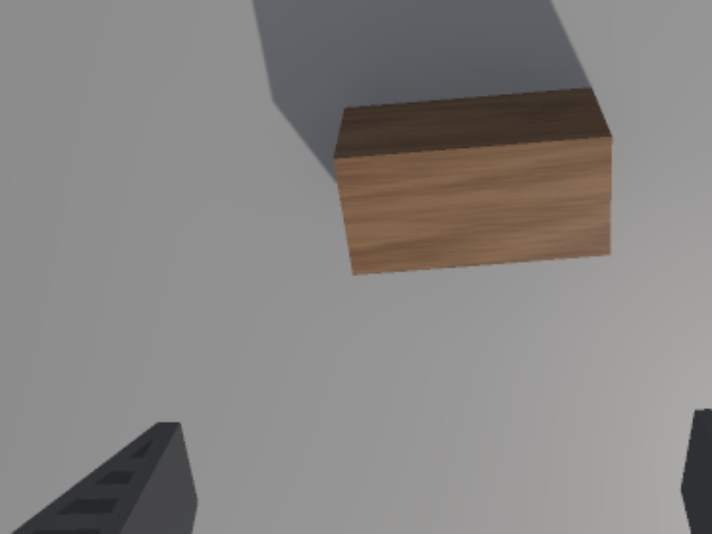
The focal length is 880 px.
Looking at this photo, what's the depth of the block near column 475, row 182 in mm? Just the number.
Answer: 162
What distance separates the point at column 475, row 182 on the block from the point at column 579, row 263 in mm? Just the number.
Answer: 48
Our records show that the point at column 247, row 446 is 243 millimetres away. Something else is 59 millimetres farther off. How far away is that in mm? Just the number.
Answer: 302
